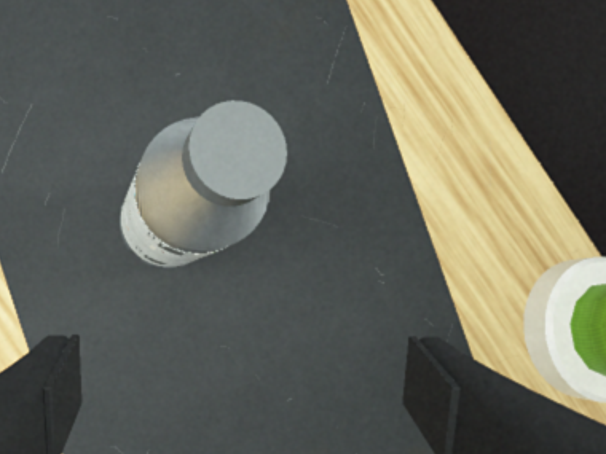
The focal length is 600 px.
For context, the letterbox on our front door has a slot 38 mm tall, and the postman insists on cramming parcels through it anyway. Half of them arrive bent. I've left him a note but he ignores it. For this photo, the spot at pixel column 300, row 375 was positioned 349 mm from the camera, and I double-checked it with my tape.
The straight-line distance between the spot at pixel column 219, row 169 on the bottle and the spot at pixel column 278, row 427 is 209 mm.
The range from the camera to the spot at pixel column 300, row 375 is 349 mm.
